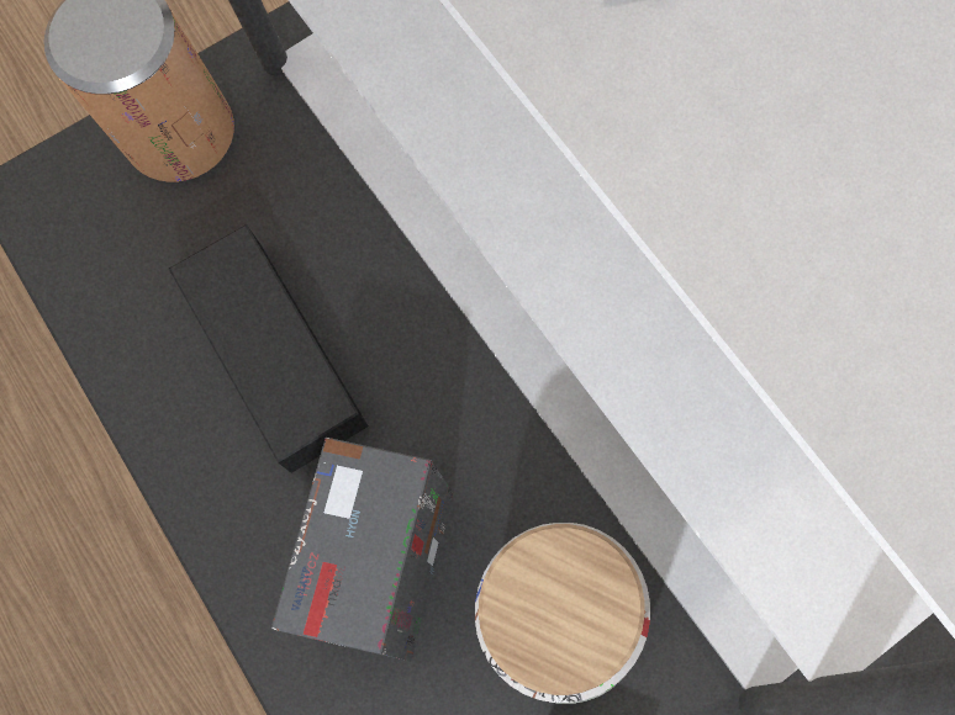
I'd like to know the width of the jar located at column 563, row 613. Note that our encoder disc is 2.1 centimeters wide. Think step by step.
Distance from the camera ≈ 56.5 cm
Edges: (475, 613), (649, 613)
Size in the image = 649 − 475 = 174 px
Focal length ≈ 1280 px
Real size = distance from the camera × size in the image ÷ focal length = 56.5 × 174 ÷ 1280 = 7.7 cm
